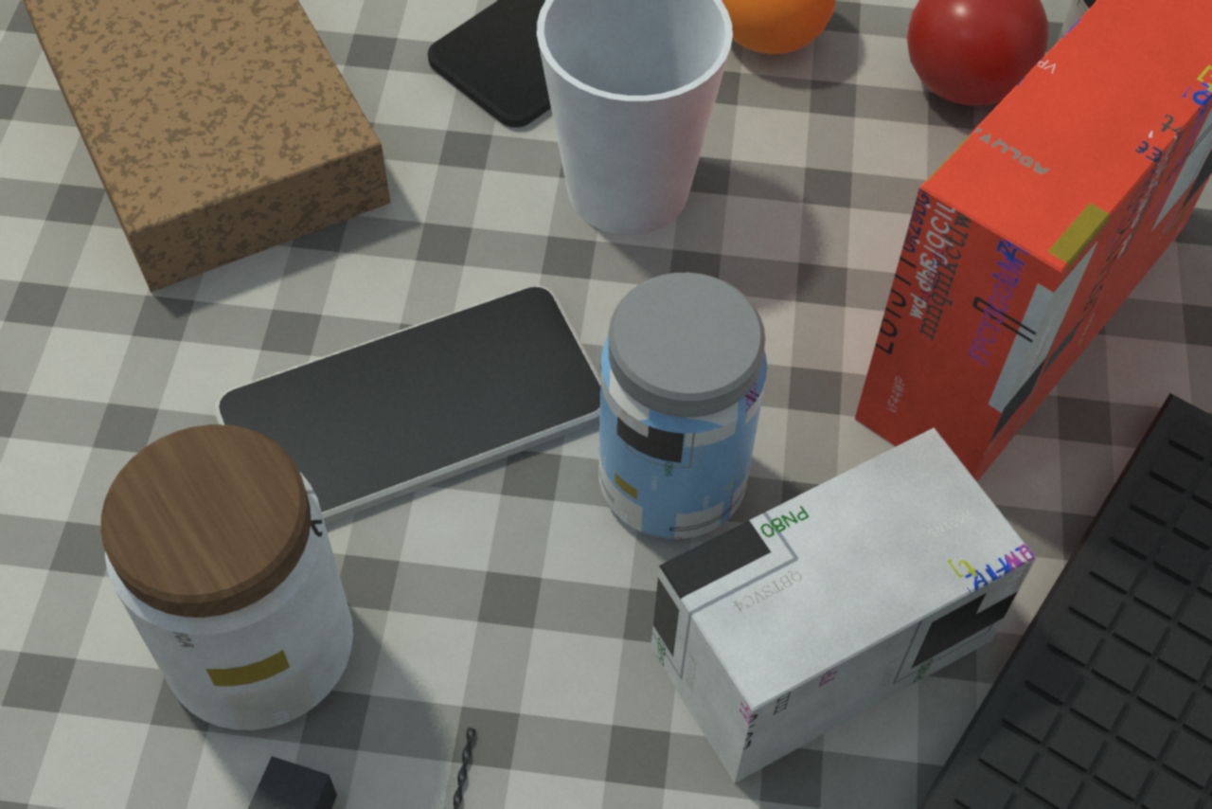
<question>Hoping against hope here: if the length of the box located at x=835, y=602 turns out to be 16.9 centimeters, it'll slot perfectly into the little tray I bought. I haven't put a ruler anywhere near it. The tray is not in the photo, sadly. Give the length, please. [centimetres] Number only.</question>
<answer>13.8</answer>
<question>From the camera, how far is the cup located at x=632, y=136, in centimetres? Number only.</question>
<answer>66.4</answer>
